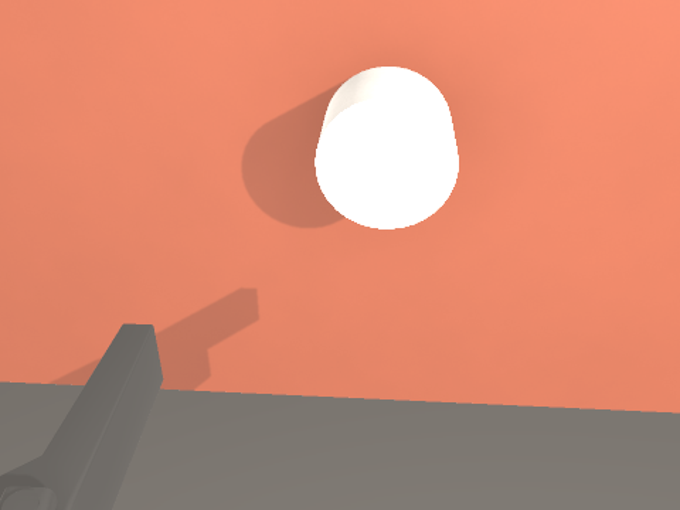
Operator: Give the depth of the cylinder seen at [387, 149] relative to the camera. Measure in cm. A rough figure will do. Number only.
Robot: 21
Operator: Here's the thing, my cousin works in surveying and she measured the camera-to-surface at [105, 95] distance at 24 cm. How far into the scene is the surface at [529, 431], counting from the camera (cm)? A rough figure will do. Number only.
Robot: 52
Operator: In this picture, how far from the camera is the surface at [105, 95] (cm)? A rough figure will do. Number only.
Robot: 24
